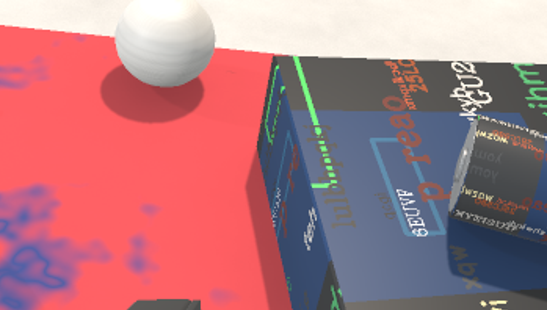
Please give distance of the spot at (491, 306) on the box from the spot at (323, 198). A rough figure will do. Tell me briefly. My estimate is 6 centimeters.
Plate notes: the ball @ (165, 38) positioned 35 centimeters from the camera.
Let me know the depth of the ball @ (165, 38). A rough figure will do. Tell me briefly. 35 centimeters, going by the figure you gave.
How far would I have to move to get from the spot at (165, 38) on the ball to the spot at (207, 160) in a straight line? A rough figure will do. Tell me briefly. It comes to 5 centimeters.
